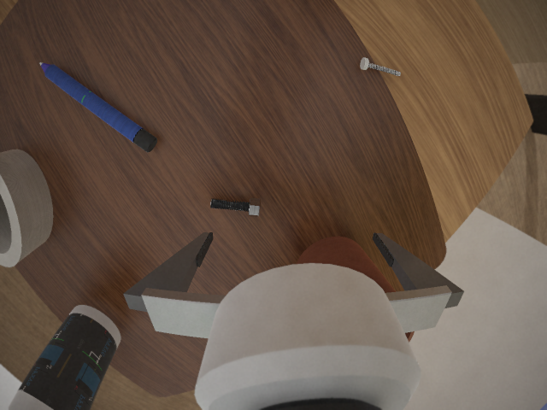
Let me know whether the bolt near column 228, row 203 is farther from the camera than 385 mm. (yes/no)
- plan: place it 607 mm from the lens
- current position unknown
No
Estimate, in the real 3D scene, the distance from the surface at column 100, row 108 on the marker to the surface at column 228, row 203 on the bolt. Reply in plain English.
Estimated: 122 mm.
